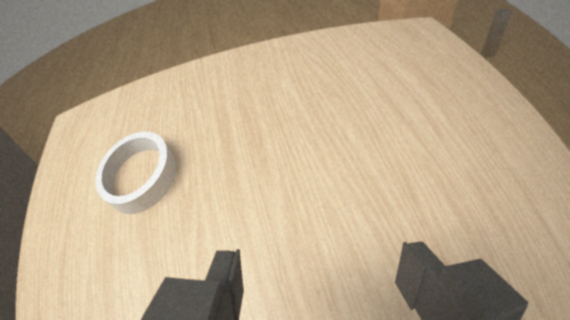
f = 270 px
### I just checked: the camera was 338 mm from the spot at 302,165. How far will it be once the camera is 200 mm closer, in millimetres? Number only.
138

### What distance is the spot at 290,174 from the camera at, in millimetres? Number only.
332

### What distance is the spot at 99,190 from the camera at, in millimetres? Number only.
305

